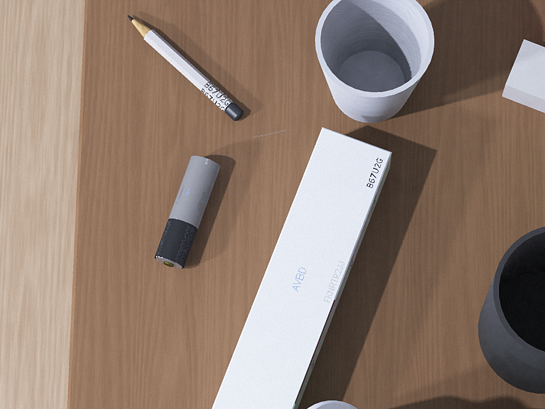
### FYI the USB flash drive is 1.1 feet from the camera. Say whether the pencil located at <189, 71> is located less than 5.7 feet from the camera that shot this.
Yes

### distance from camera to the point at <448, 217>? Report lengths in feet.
That's 4.2 feet.

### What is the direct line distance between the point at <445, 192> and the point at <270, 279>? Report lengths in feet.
Somewhere around 0.4 feet.

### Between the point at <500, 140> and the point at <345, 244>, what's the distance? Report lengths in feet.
About 0.4 feet, straight-line.

